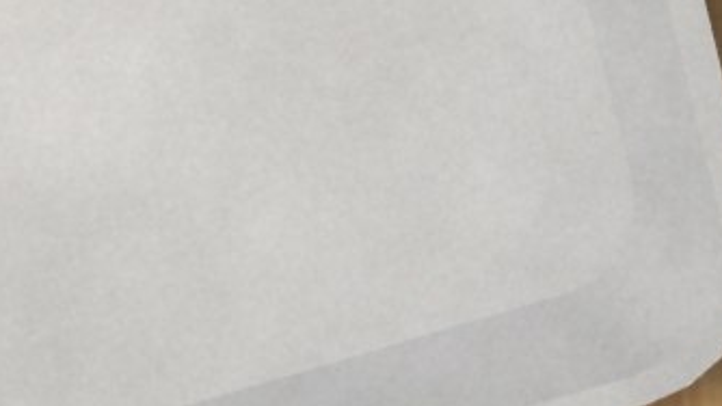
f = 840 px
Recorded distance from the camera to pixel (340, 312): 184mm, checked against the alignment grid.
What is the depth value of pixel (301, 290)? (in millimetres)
183mm.

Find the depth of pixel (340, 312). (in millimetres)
184mm.

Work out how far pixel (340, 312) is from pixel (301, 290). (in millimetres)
10mm.

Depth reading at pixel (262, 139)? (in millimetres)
175mm.

